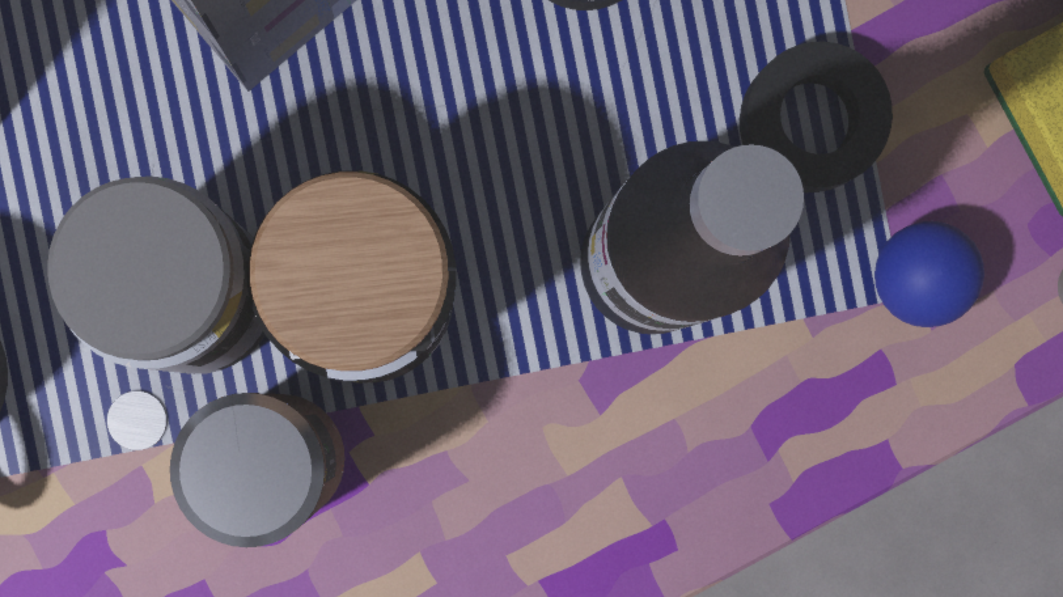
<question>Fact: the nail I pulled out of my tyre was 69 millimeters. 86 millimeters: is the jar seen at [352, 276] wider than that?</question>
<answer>nope</answer>
